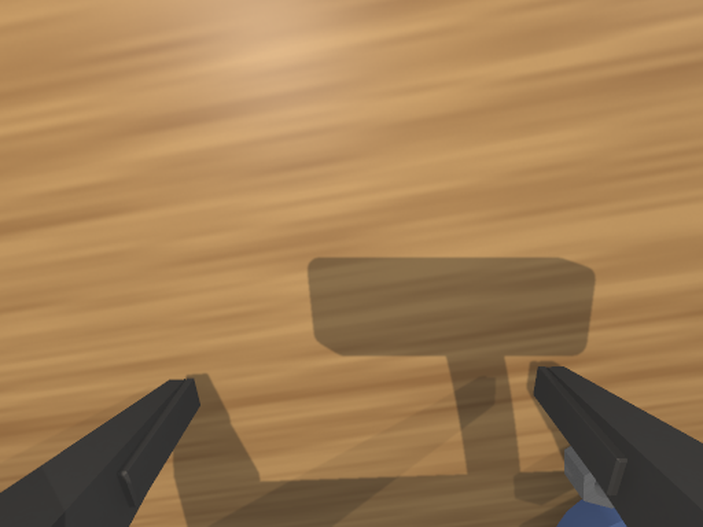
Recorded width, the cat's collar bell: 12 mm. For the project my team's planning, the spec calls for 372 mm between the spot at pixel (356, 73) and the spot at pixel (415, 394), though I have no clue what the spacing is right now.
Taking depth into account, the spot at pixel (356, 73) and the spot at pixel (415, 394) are 96 mm apart.
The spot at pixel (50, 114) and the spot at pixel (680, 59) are 157 mm apart.
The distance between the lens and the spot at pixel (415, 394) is 107 mm.
